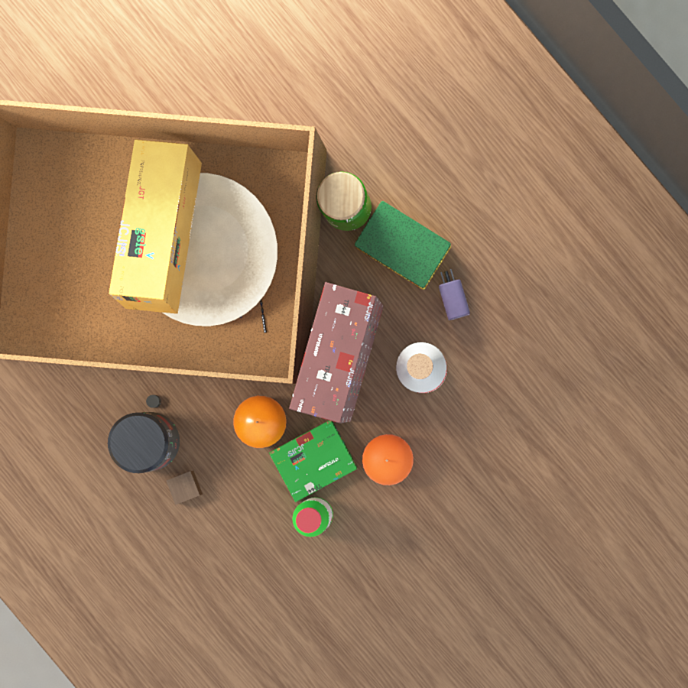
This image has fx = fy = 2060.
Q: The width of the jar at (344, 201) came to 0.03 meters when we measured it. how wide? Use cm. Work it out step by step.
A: Physical size = 3.0 cm (your figure)
Answer: 3.0 cm
